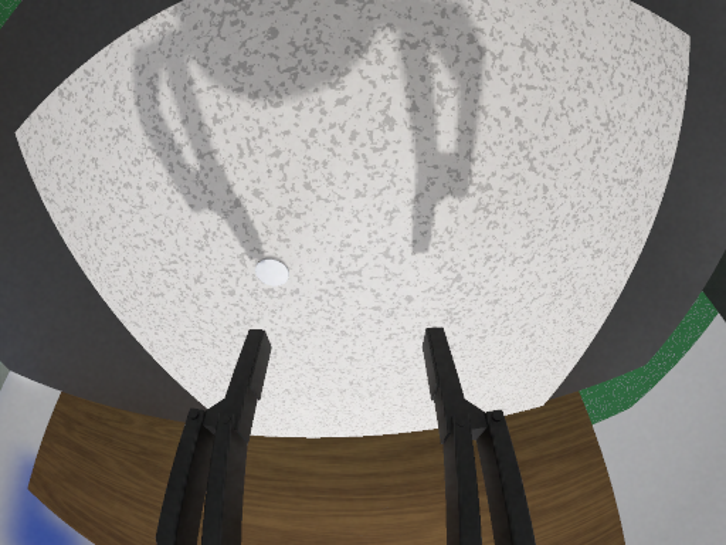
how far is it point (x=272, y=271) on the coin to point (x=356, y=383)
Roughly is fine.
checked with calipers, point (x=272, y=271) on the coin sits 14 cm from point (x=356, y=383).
Going straight from point (x=272, y=271) on the coin to point (x=356, y=383) covers 14 cm.

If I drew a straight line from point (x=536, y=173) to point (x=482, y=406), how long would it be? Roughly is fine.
Between point (x=536, y=173) and point (x=482, y=406), the distance is 28 cm.

